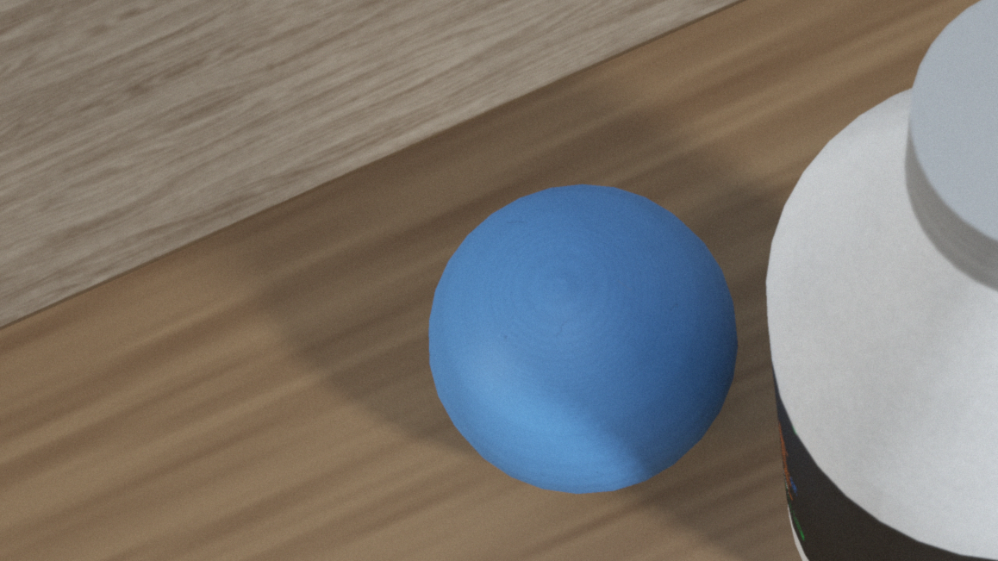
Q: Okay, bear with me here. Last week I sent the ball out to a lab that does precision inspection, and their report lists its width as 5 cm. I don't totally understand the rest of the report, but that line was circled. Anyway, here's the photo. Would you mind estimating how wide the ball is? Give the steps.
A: Physical span ≈ 5.0 cm (given)
There's nothing to calculate: the width is 5.0 cm.
